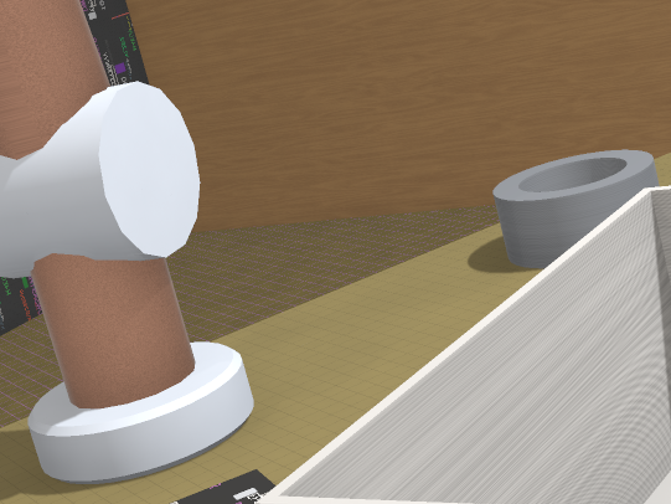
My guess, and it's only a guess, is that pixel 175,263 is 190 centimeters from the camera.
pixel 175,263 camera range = 471.1 centimeters
